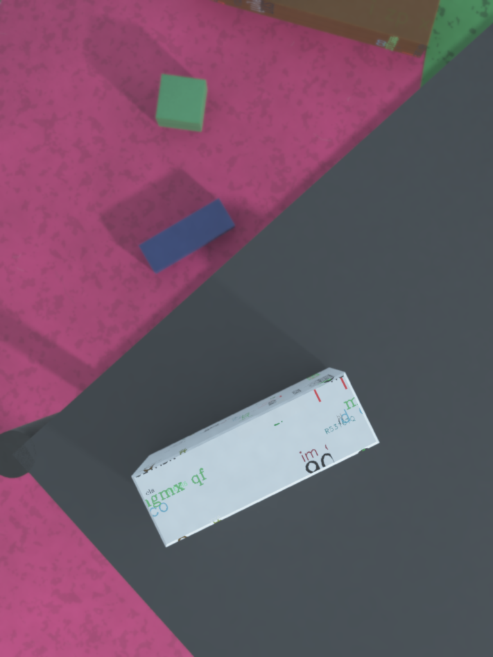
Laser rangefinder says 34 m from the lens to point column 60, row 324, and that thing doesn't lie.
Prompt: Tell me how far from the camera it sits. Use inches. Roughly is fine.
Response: That 34 m doesn't fit this picture. I'd estimate 34 inches.

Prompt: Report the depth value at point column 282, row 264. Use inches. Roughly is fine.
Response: 18 inches

